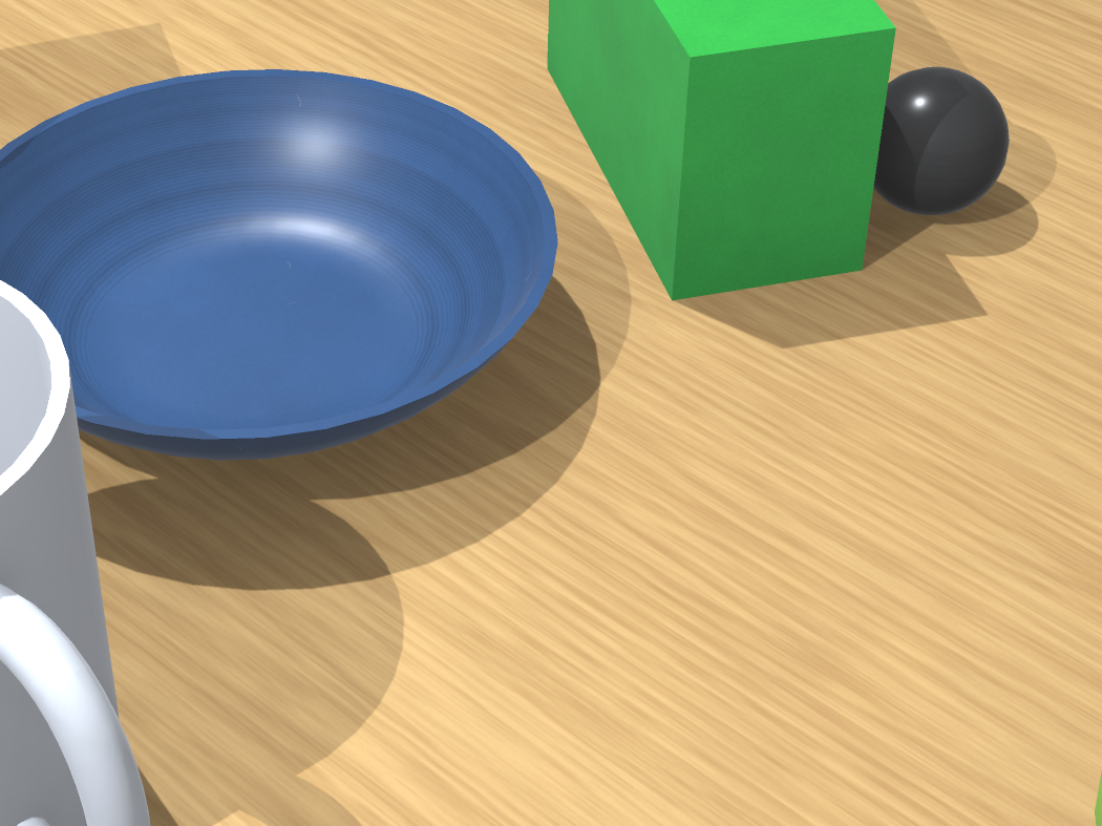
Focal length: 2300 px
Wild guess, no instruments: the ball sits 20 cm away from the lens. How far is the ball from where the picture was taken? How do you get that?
Physical size ≈ 3.1 cm
Endpoints: (882, 133), (1006, 151)
Size in pixels = √((1006 − 882)² + (151 − 133)²) = 125 px
Distance = focal length × physical size ÷ size in pixels = 2300 × 3.1 ÷ 125 = 57.0 cm
